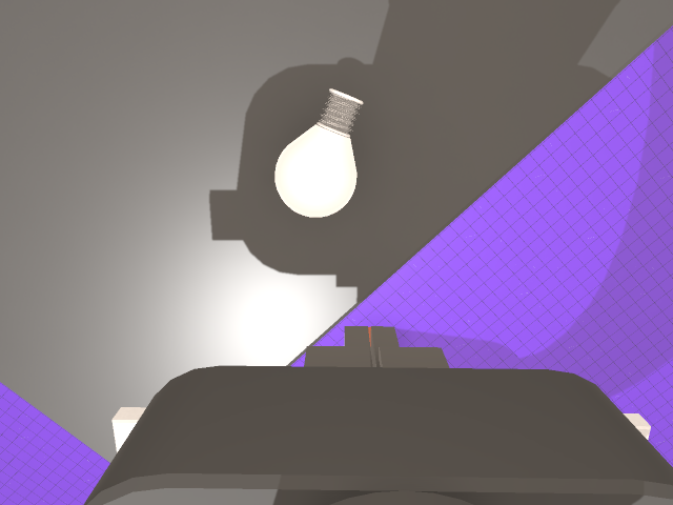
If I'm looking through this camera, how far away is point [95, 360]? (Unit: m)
0.196 metres

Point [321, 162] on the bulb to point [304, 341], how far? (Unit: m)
0.079 metres

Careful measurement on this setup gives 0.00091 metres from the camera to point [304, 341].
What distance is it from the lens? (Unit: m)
That 0.00091 metres doesn't fit this picture. I'd estimate 0.193 metres.

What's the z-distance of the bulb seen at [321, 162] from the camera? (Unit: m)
0.147 metres

